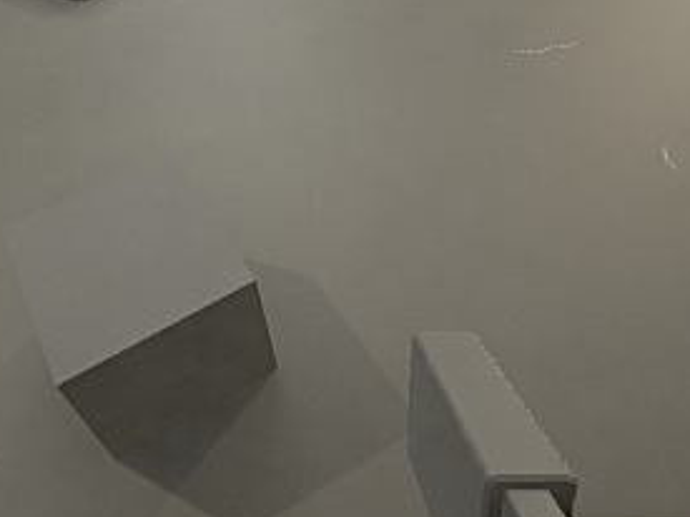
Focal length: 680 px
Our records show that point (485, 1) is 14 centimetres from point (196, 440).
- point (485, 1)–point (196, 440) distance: 14 centimetres
